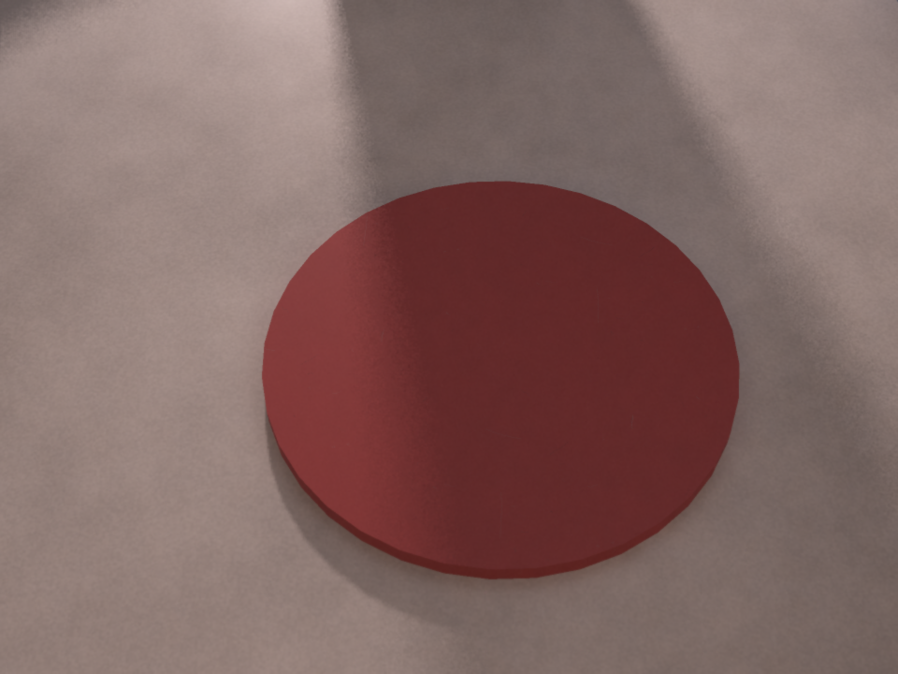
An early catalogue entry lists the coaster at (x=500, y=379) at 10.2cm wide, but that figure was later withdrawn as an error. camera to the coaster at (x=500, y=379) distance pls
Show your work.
Actual span ~ 9.4 cm
Edges: (262, 380), (738, 380)
Apparent span = 738 - 262 = 476 px
Focal length ~ 1260 px
Distance = focal length * actual span / apparent span = 1260 * 9.4 / 476 = 24.9 cm
